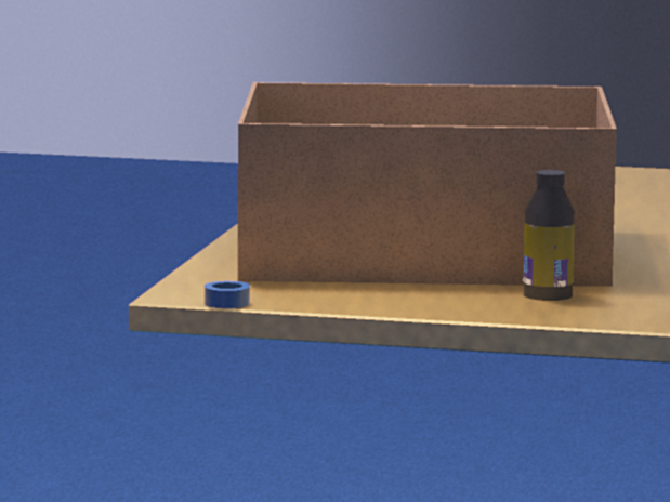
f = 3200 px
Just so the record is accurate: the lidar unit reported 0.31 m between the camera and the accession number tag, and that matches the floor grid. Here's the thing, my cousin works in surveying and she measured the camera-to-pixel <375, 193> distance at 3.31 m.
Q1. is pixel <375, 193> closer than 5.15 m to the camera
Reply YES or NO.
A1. YES

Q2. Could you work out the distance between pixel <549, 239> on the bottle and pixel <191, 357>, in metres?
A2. 2.75 m

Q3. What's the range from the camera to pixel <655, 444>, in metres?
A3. The depth is 5.35 m.

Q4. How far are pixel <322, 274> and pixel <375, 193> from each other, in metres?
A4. I get 0.1 m.

